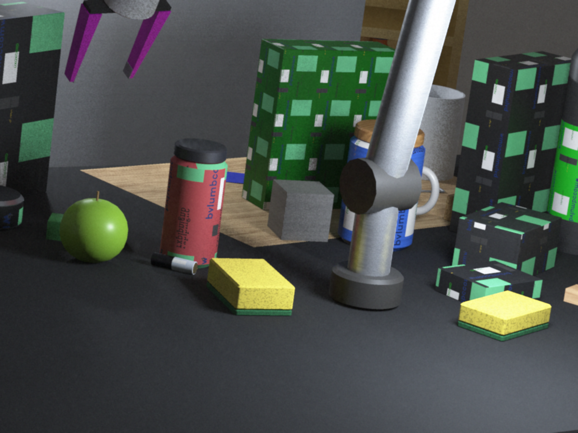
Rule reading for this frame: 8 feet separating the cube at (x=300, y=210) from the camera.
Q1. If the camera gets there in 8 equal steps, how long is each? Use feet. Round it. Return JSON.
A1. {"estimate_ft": 1}

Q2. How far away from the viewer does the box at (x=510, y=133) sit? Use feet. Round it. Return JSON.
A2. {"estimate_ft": 8}

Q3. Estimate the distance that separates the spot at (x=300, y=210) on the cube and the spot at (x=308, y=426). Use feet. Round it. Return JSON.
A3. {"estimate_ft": 2}

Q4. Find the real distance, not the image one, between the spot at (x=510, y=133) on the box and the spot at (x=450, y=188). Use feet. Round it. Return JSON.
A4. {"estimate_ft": 1}

